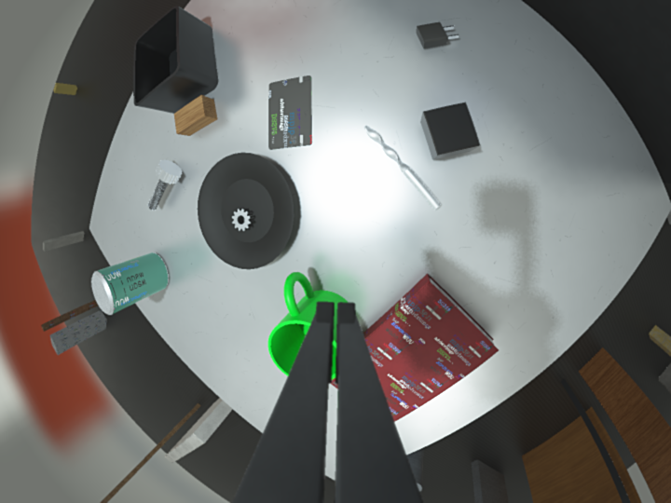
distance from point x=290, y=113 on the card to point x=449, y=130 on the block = 0.174 metres
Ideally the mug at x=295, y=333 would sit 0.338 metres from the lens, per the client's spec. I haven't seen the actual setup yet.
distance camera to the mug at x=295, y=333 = 0.313 metres
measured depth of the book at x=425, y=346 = 0.268 metres
